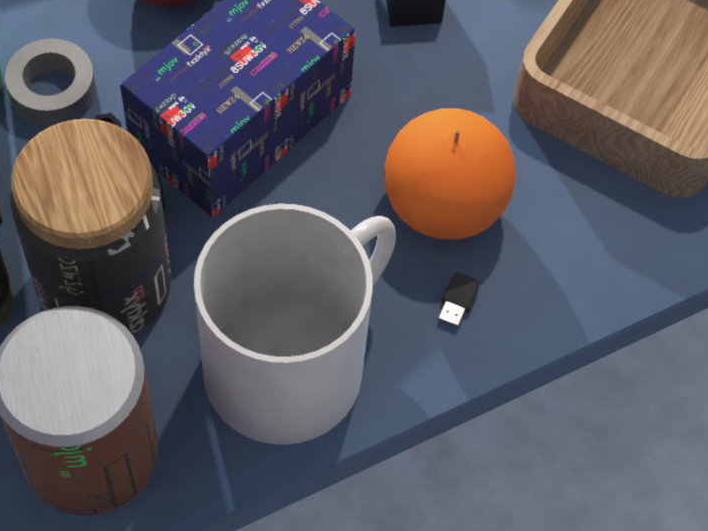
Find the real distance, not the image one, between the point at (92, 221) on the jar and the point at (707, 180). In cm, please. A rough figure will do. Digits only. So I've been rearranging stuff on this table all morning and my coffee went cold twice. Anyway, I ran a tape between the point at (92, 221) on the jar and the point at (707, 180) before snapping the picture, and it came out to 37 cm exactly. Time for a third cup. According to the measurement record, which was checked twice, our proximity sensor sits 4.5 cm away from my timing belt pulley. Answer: 37
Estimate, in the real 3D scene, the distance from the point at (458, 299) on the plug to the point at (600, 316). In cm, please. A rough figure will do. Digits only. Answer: 8
